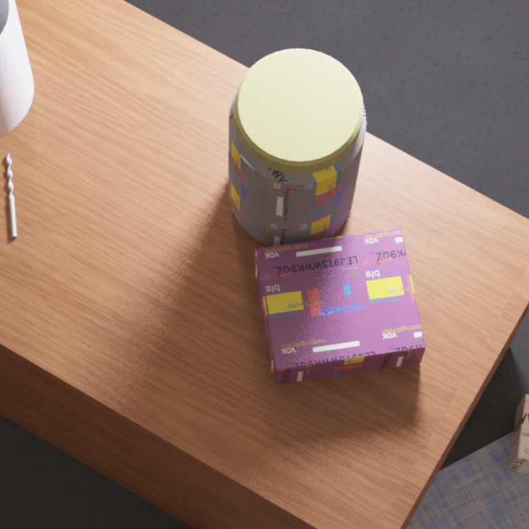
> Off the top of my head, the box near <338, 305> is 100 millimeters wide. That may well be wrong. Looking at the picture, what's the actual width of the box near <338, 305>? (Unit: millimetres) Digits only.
87
